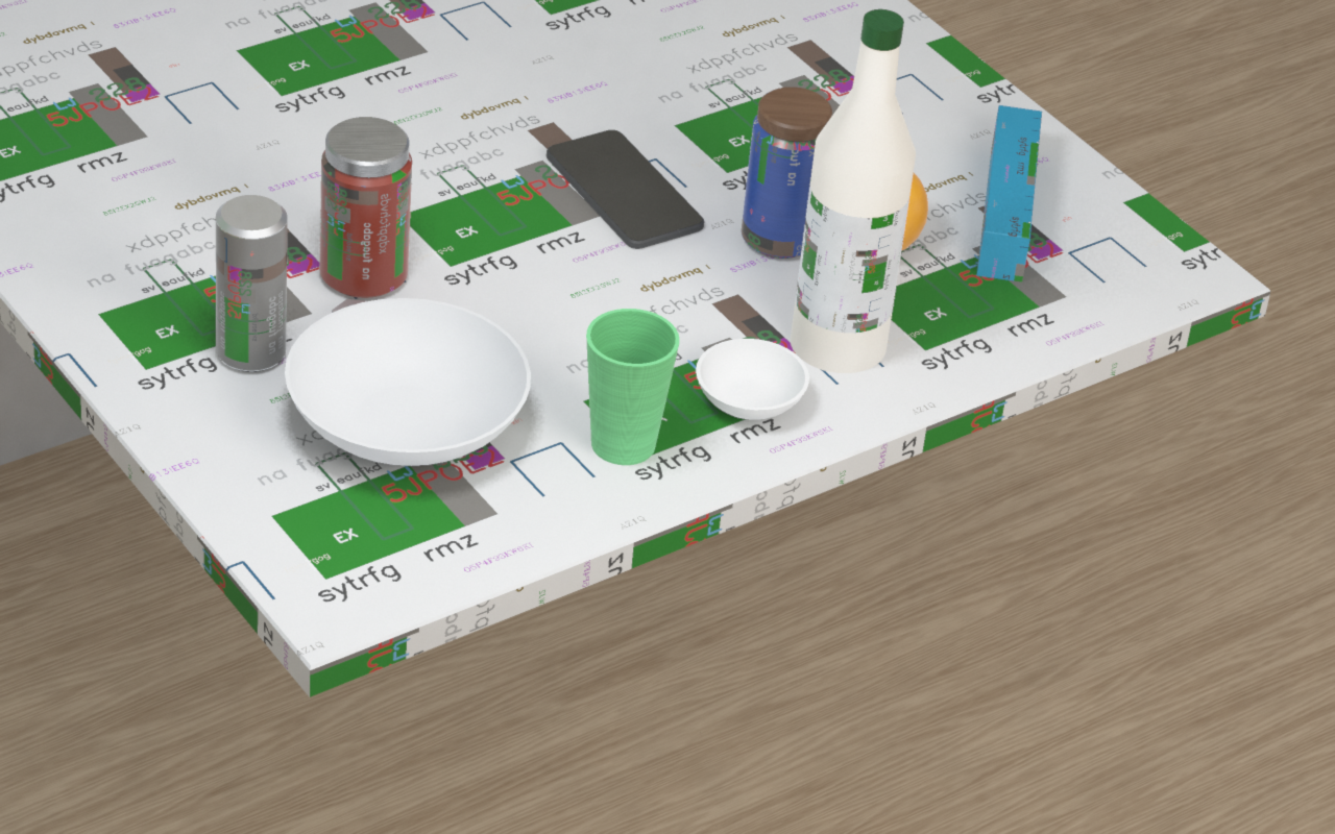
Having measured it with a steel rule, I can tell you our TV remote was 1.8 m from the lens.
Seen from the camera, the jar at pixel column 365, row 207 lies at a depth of 2.64 m.
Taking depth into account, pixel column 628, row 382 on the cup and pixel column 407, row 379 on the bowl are 0.2 m apart.
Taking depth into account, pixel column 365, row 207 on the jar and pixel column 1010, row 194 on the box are 0.54 m apart.
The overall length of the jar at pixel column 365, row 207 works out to 0.14 m.
